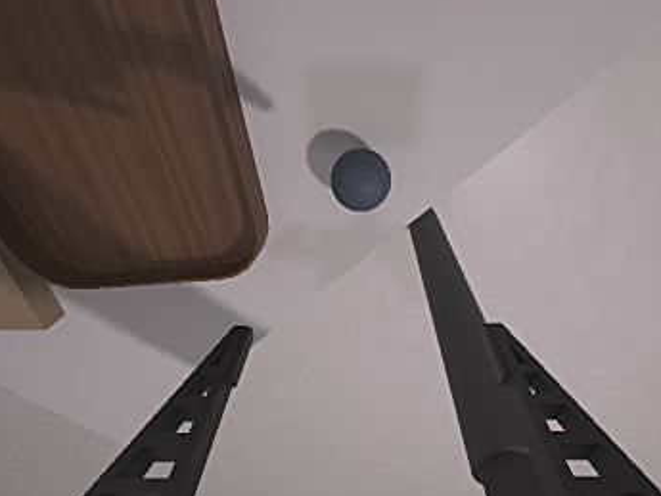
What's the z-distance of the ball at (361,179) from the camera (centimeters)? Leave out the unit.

21.5

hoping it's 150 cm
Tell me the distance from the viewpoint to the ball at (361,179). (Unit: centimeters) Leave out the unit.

21.5

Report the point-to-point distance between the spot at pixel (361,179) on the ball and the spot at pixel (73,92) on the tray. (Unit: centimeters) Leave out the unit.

18.9

